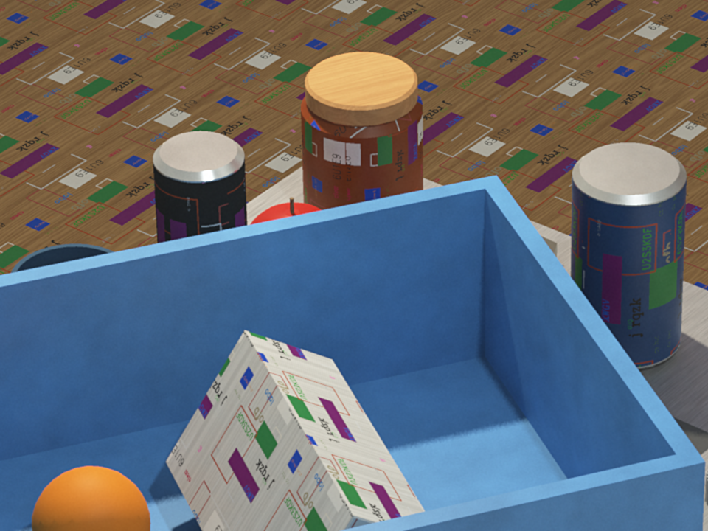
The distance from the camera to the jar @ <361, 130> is 236 cm.
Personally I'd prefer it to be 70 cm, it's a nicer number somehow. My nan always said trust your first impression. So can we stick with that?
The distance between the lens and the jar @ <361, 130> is 236 cm.
